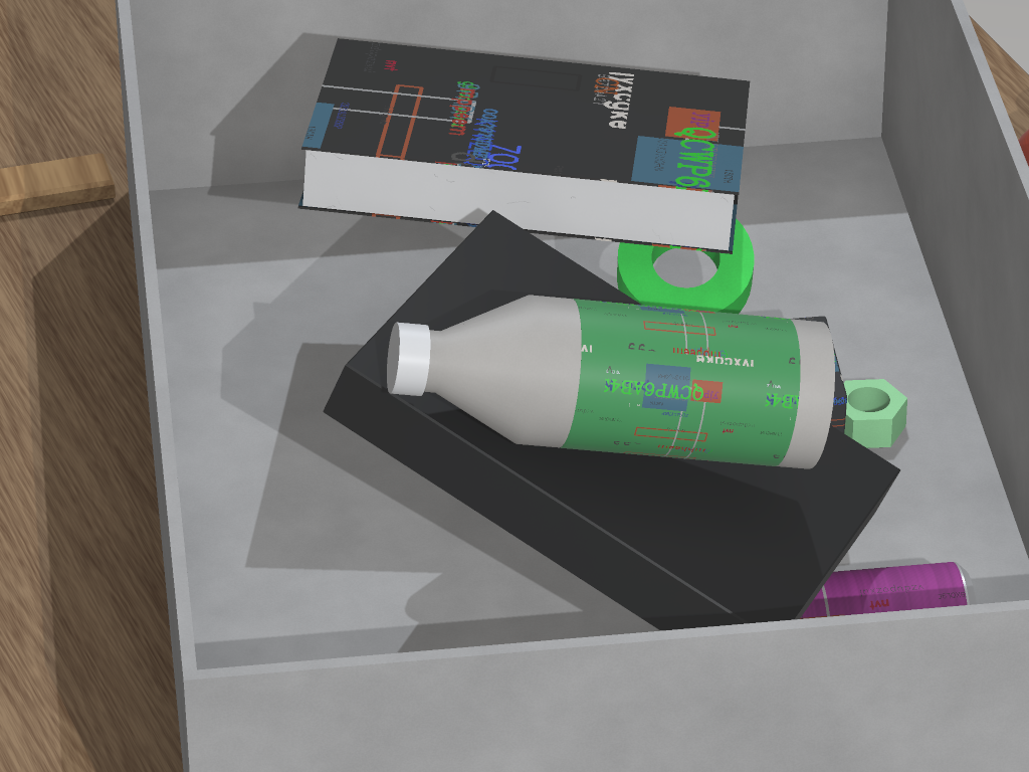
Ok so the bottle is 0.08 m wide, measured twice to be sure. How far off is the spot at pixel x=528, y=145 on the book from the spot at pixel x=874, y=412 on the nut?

0.27 m

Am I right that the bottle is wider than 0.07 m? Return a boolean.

true

